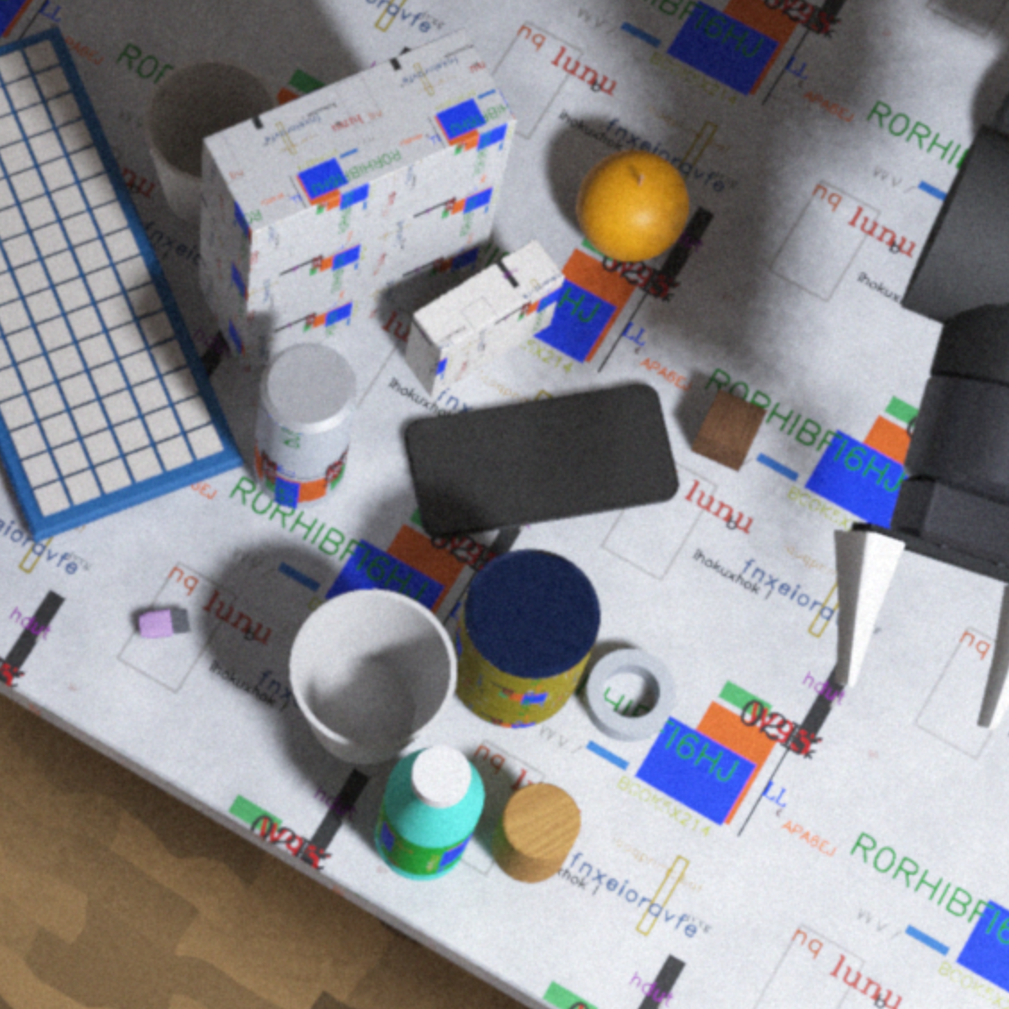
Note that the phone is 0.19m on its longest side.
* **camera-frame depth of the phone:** 2.33m
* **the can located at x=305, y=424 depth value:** 2.17m
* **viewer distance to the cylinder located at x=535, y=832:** 2.18m
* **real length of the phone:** 0.19m
